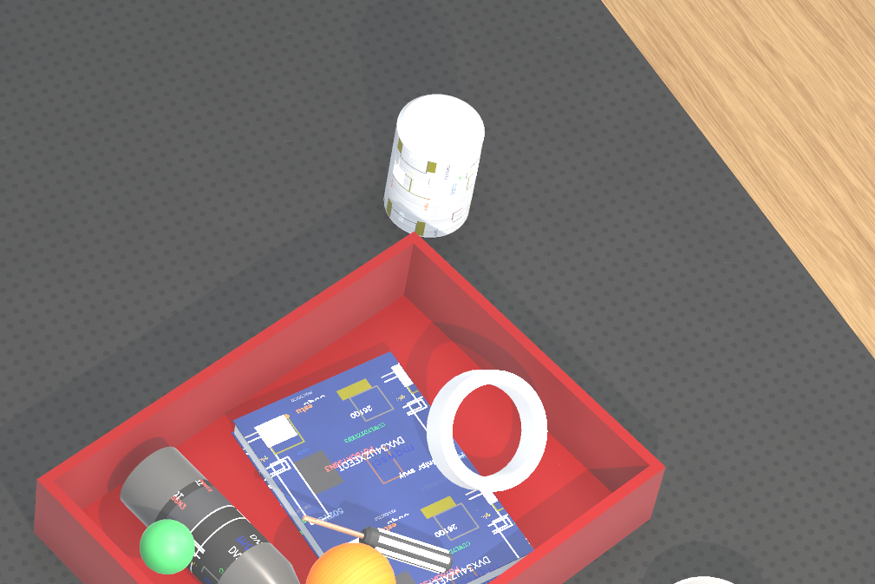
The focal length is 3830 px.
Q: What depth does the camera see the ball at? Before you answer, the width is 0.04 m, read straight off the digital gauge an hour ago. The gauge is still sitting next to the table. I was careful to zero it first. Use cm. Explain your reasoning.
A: True size ~ 4.0 cm (as stated)
Edge pixels: (148, 566), (186, 527)
Size in the image = sqrt((186 - 148)**2 + (566 - 527)**2) = 54 px
Distance from the camera = focal length * true size / size in the image = 3830 * 4.0 / 54 = 283.7 cm
